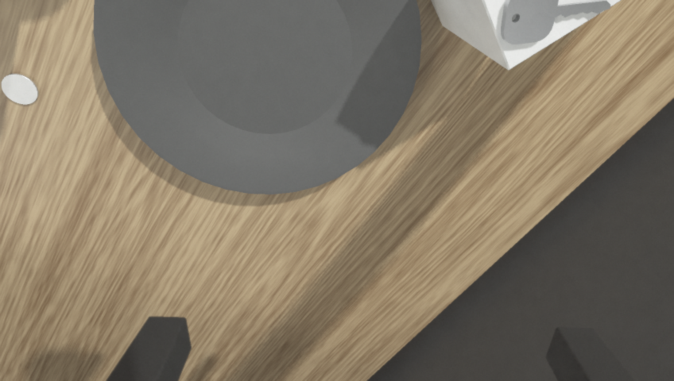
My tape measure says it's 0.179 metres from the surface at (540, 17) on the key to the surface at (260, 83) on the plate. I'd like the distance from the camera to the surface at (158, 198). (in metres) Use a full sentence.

The camera is separated from the surface at (158, 198) by 0.34 metres.

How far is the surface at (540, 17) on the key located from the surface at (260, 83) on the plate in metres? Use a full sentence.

The direct distance between the surface at (540, 17) on the key and the surface at (260, 83) on the plate works out to 0.179 metres.

